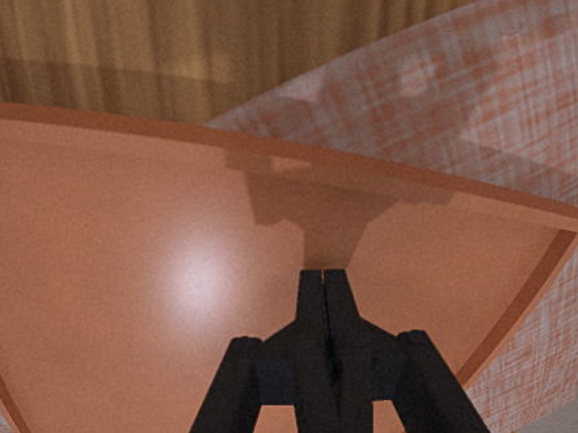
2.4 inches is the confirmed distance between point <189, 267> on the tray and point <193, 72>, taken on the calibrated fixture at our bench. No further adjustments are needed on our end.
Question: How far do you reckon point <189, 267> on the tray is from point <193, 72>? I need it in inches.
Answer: Using the given value, 2.4 inches.

